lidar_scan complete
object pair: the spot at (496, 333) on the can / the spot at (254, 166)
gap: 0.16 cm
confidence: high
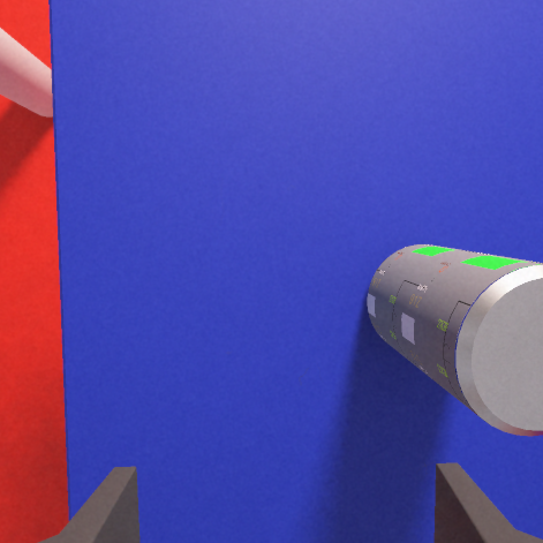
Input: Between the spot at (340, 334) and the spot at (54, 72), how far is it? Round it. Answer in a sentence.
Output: It's about 0.22 metres.
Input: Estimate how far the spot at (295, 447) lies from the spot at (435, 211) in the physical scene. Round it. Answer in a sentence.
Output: My estimate is 0.17 metres.
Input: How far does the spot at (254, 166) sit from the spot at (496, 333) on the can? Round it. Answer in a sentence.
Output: Roughly 0.16 metres. The 0.16 cm figure must have the wrong number or unit.
